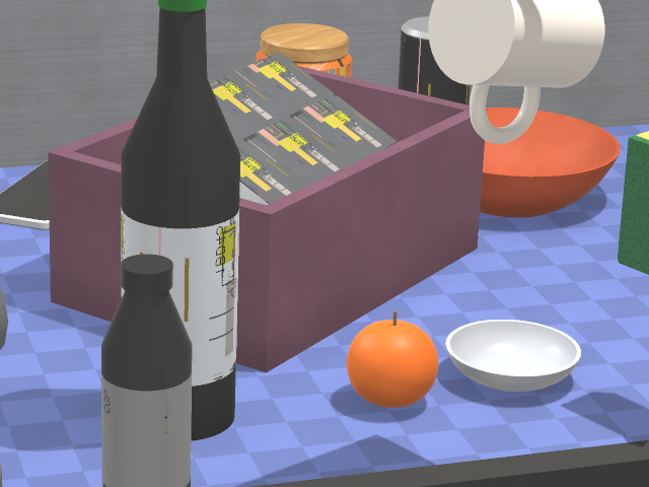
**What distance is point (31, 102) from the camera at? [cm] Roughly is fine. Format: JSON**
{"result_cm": 210}

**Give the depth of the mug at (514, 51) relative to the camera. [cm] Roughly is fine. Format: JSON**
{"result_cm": 115}

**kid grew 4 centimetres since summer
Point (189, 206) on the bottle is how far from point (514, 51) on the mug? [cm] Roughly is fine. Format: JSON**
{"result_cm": 24}

